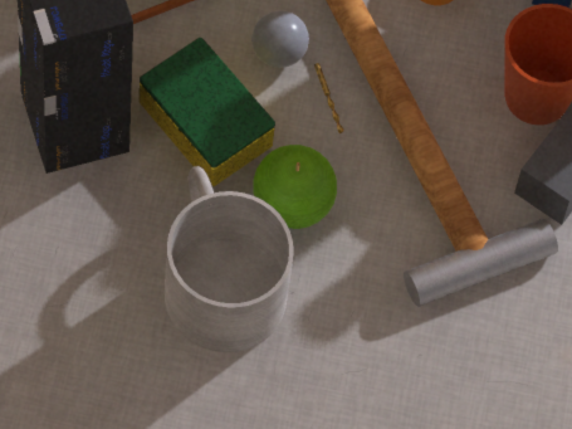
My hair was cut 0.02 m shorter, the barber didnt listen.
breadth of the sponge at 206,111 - 0.07 m
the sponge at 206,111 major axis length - 0.1 m
